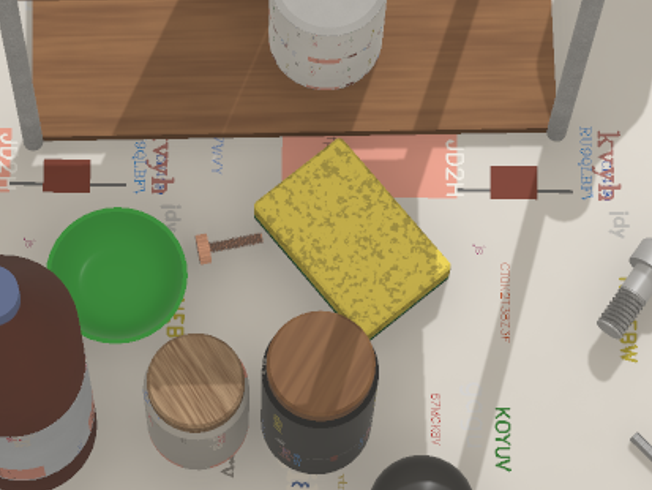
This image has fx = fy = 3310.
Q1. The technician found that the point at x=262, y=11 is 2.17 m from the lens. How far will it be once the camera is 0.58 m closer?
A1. 1.59 m

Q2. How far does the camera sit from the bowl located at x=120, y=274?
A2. 2.12 m

